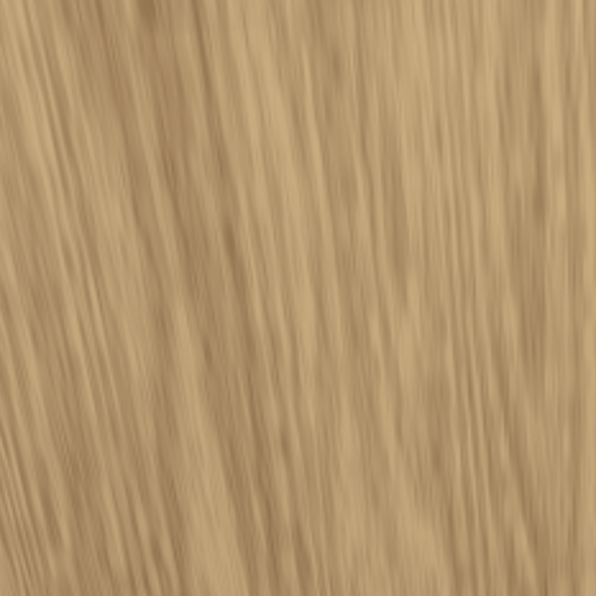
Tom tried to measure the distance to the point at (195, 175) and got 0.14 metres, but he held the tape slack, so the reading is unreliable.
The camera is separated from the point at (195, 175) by 0.17 metres.
